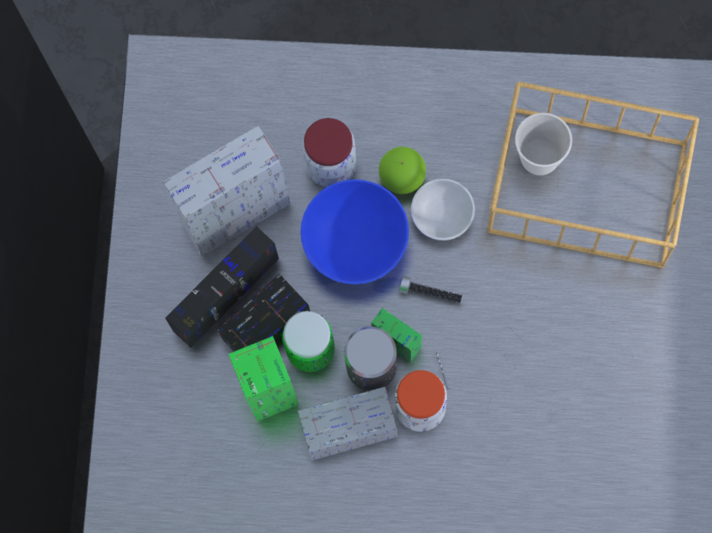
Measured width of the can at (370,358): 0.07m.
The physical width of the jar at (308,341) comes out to 0.07m.
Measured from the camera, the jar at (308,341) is 2.49m away.
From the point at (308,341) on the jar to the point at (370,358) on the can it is 0.09m.
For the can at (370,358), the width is 0.07m.
